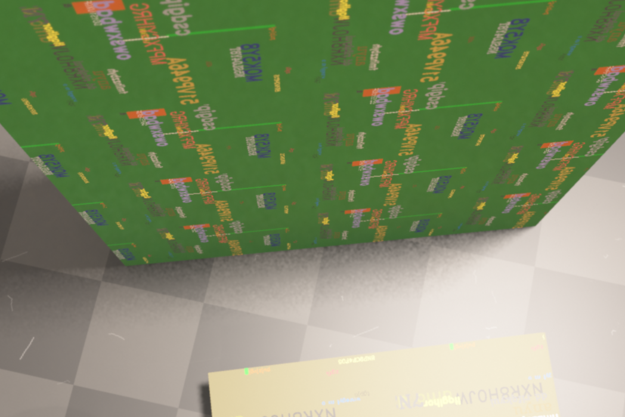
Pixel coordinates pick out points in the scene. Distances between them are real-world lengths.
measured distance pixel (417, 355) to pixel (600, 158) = 13.7 centimeters
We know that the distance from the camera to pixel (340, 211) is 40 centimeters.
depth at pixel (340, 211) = 40 centimeters
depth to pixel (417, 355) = 42.2 centimeters
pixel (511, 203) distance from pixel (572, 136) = 8.4 centimeters
